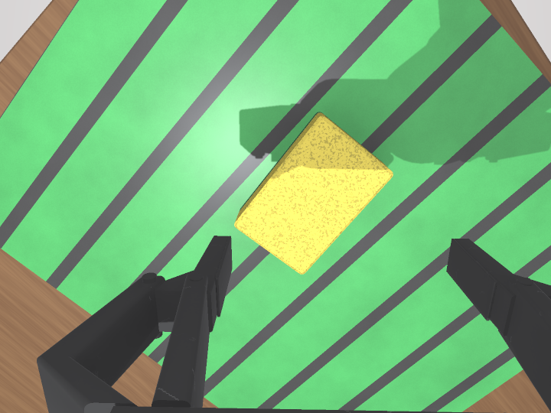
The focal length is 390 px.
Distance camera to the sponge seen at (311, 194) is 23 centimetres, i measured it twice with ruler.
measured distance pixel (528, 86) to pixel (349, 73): 11 centimetres.
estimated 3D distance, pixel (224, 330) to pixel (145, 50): 20 centimetres.
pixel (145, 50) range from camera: 24 centimetres.
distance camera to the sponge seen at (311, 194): 23 centimetres.
